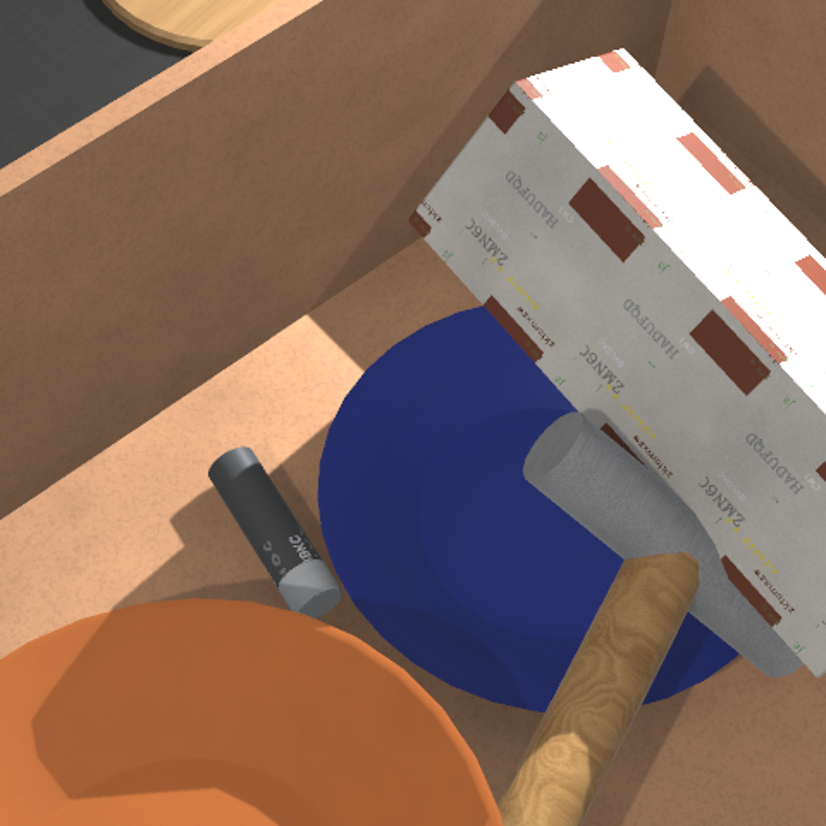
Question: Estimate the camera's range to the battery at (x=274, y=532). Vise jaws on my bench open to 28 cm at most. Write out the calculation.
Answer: Physical size ≈ 6.7 cm
Edge pixels: (224, 455), (324, 612)
Size in pixels = √((324 - 224)² + (612 - 455)²) = 186 px
Focal length ≈ 2150 px
Depth = focal length × physical size / size in pixels = 2150 × 6.7 / 186 = 77.4 cm
